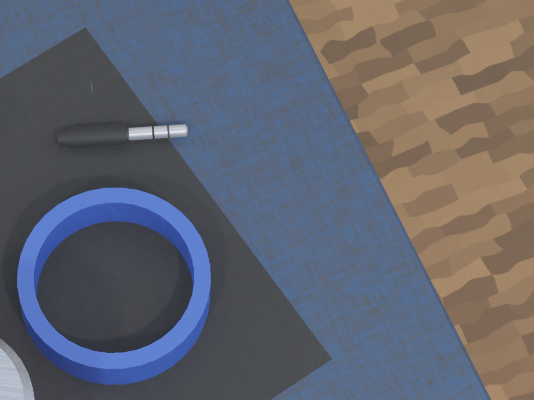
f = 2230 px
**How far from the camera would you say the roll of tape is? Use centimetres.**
107.7 cm

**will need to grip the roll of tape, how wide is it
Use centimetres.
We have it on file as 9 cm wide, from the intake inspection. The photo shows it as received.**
9 cm

